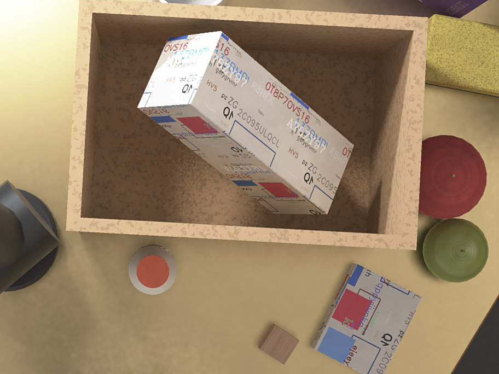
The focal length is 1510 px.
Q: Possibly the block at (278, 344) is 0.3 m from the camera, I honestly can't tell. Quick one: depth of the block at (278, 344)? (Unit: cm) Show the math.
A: Actual size: about 3.1 cm
Opposite edges: (265, 335), (291, 352)
Apparent size = sqrt((291 - 265)^2 + (352 - 335)^2) = 31 px
Distance = focal length * actual size / apparent size = 1510 * 3.1 / 31 = 151.0 cm
